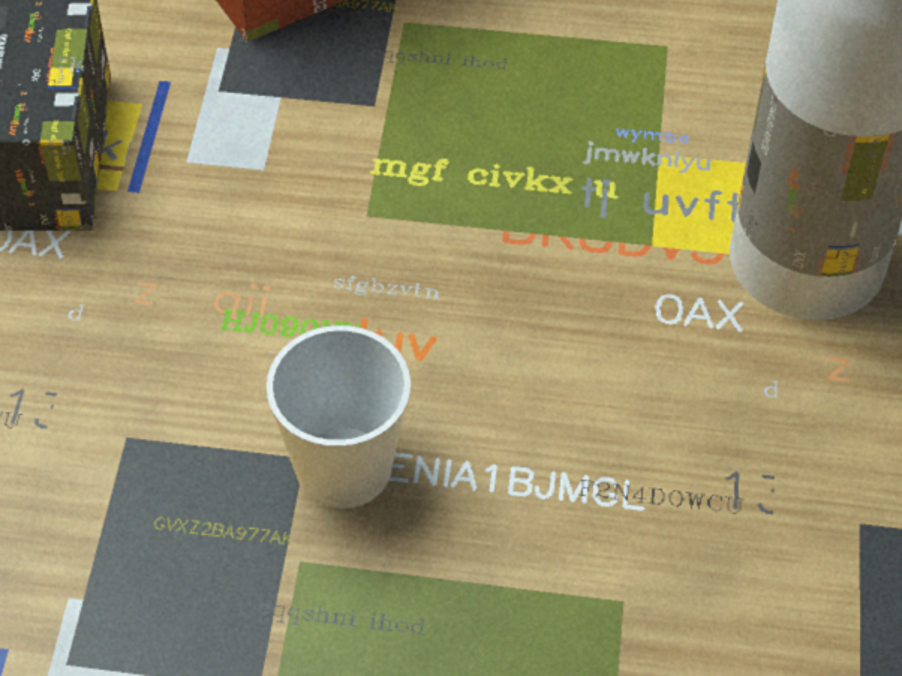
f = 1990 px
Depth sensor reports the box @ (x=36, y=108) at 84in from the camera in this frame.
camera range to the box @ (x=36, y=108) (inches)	84
